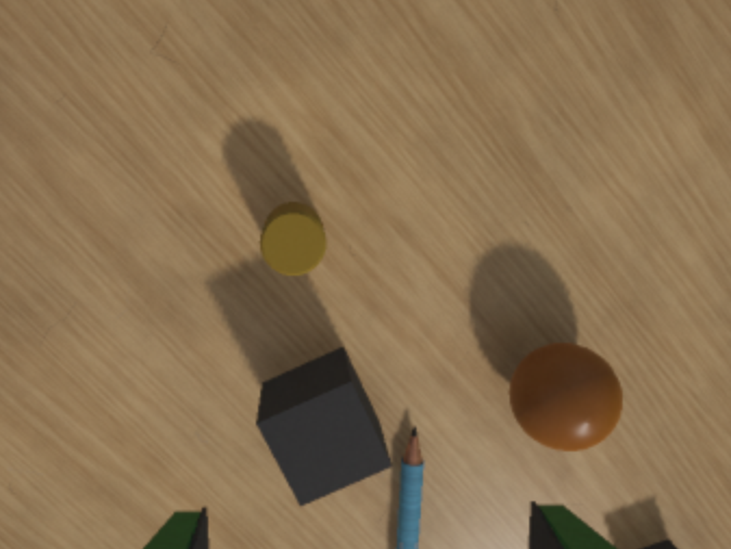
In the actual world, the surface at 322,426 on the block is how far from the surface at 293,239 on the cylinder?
6.9 cm.
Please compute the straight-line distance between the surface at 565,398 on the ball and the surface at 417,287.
7.1 cm.
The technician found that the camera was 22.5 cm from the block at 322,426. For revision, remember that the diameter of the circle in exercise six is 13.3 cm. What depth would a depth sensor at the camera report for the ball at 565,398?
23.1 cm.
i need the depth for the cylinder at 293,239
21.9 cm.
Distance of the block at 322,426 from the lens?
22.5 cm.
